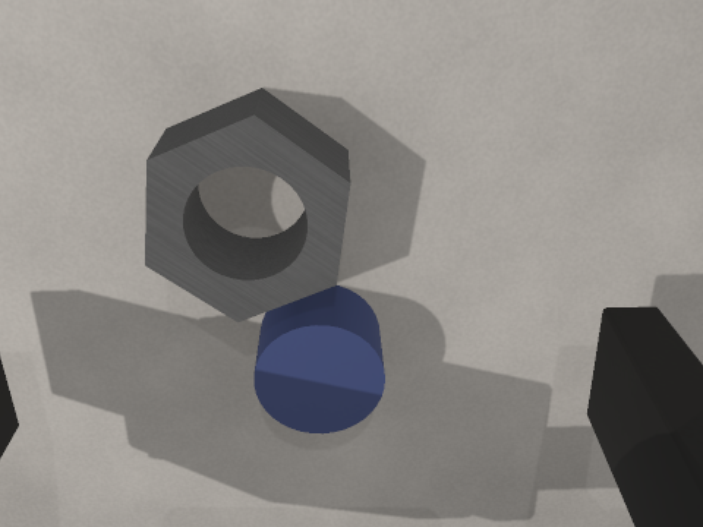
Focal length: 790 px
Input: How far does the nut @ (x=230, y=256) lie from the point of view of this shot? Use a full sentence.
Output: The nut @ (x=230, y=256) has a depth from the camera of 5.5 inches.
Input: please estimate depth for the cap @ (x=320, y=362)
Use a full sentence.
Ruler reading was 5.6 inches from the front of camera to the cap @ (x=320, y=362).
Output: The cap @ (x=320, y=362) sits 5.6 inches from the camera.
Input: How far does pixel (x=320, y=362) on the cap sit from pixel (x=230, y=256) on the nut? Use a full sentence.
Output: The vector from pixel (x=230, y=256) on the nut to pixel (x=320, y=362) on the cap has a length of 1 inch.
